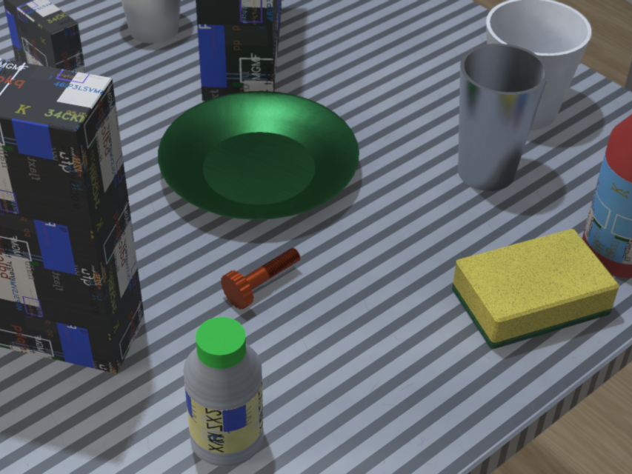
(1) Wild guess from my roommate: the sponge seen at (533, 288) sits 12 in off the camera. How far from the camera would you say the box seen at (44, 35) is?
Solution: About 36.2 in
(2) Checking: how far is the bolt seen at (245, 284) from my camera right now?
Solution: About 30.6 in
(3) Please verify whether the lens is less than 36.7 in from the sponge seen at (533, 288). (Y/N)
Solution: Y
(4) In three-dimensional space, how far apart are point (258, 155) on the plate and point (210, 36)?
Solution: About 4.4 in
